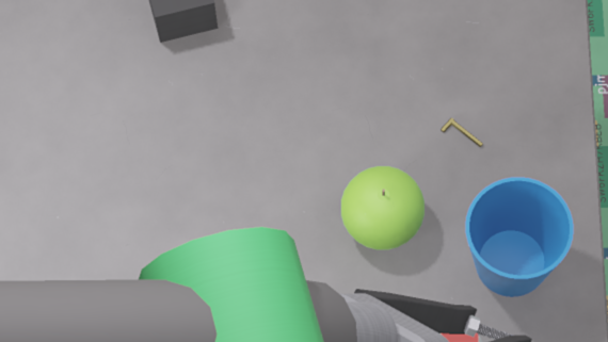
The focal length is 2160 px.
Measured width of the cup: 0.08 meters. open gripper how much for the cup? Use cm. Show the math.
Real size: about 8.0 cm (your figure)
There's nothing to calculate: the width is 8.0 cm.
